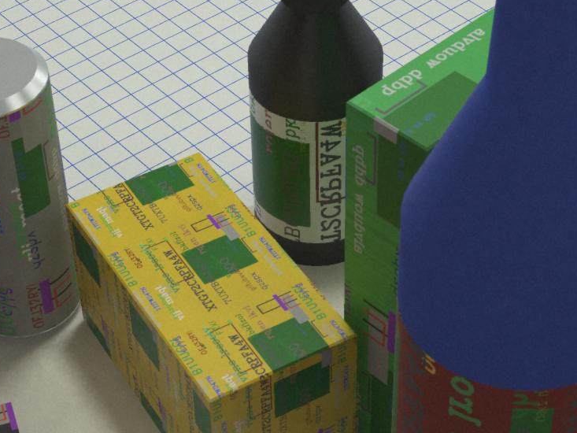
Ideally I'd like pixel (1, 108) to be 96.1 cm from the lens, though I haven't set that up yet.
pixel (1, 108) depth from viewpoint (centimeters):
59.5
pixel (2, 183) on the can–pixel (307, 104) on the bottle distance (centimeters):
13.3
